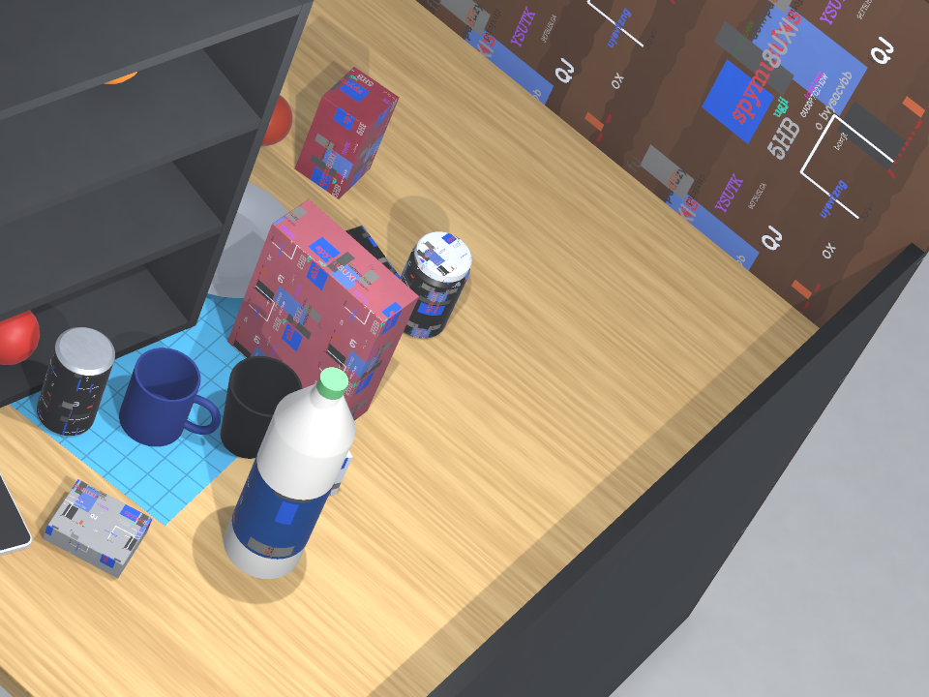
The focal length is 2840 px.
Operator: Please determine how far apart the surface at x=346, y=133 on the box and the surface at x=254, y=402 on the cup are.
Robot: About 0.39 m.
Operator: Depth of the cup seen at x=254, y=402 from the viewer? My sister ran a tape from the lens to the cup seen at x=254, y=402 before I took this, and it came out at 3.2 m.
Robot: 3.2 m.
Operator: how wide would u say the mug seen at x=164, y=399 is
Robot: About 0.1 m.
